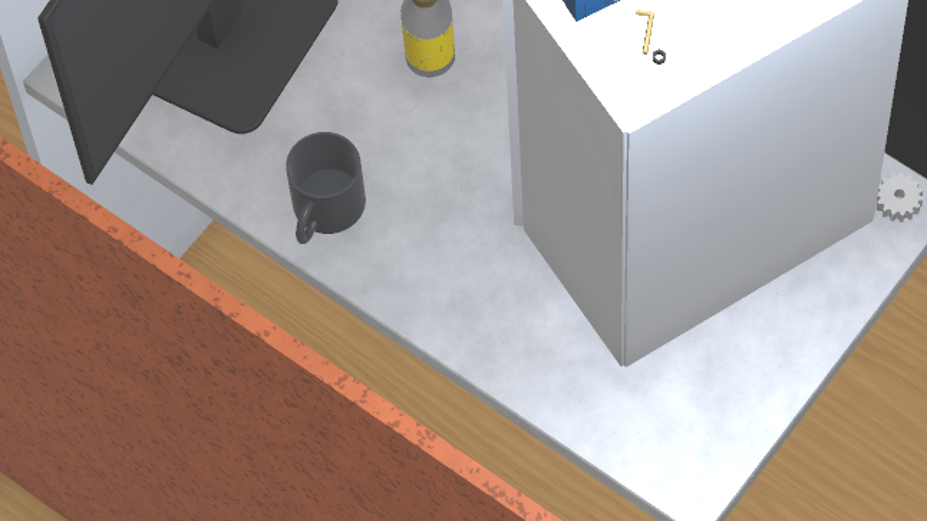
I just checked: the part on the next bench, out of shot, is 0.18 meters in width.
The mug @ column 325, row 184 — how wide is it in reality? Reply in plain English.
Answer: It measures about 0.08 meters.
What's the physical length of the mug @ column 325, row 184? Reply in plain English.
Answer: About 0.11 meters.
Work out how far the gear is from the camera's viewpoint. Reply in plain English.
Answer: Maybe 3.8 meters.
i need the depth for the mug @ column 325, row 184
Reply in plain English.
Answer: The depth is 3.82 meters.
